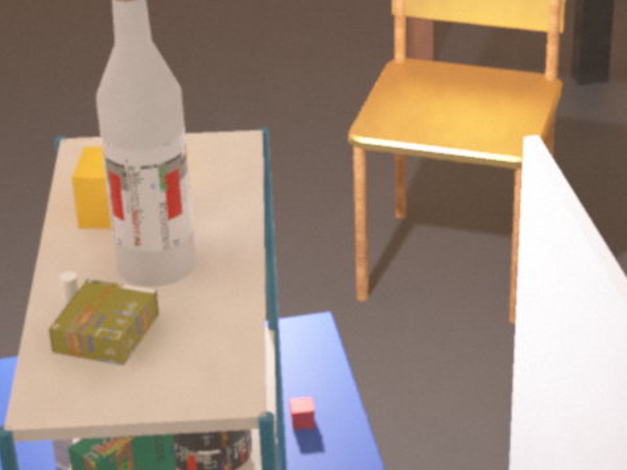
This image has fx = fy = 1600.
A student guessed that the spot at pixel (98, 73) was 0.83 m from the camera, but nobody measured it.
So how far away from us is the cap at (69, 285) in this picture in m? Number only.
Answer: 1.49
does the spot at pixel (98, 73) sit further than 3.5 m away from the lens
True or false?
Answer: True.
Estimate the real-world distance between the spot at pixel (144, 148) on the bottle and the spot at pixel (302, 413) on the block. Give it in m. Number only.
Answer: 0.81
